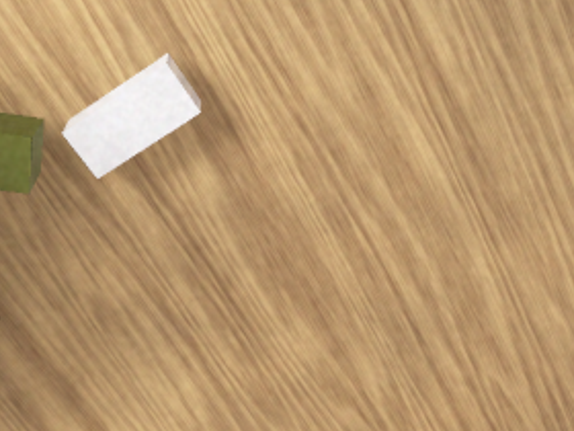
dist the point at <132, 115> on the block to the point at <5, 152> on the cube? 52 millimeters
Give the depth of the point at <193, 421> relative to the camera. 384 millimeters
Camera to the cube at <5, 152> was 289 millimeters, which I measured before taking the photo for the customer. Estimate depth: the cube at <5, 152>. 289 millimeters
